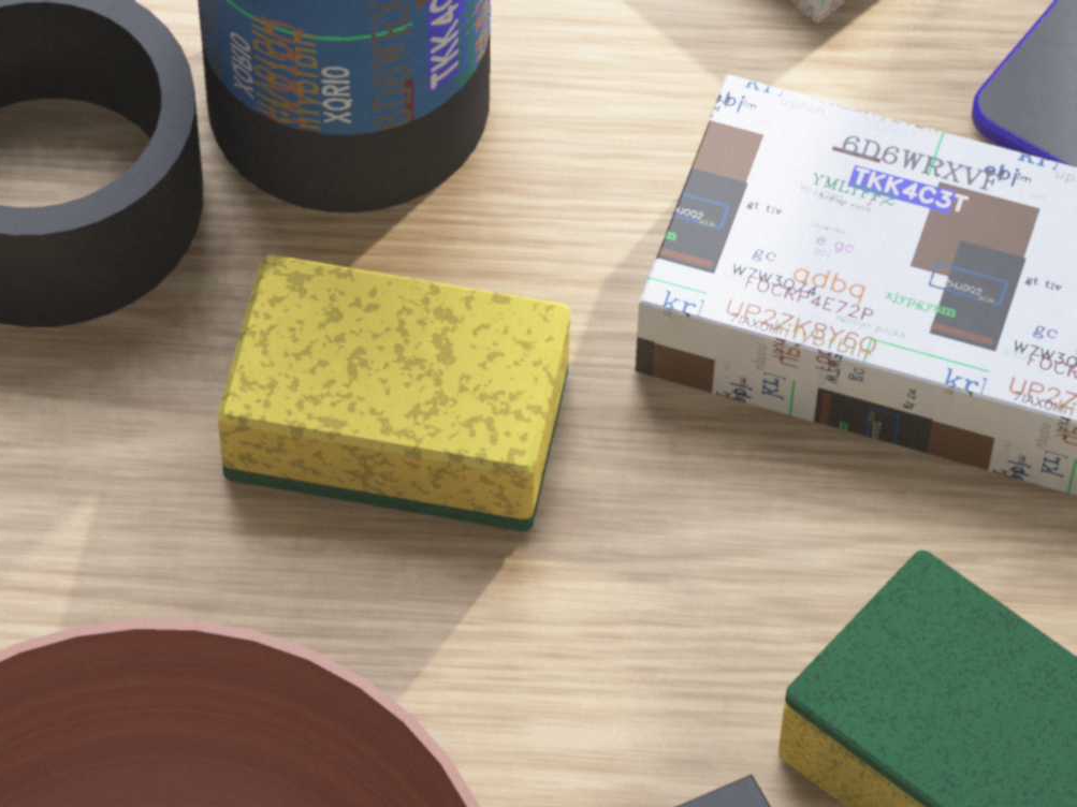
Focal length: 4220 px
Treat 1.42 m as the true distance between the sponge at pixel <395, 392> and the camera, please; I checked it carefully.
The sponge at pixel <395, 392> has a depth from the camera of 1.42 m.
